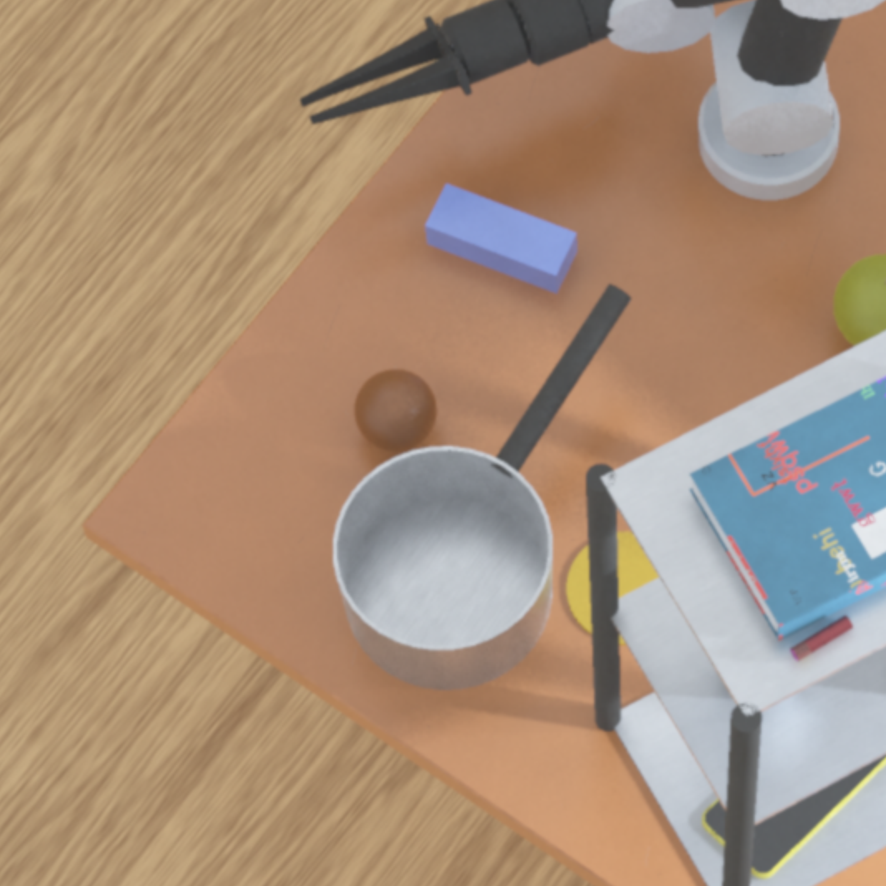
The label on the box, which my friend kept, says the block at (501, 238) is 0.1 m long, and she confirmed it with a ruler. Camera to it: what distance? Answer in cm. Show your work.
Physical size = 10.0 cm (from the question)
Endpoints: (434, 212), (569, 264)
Size in the image = sqrt((569 - 434)^2 + (264 - 212)^2) = 145 px
Focal length: about 4020 px
Distance from the camera = focal length * physical size / size in the image = 4020 * 10.0 / 145 = 277.2 cm
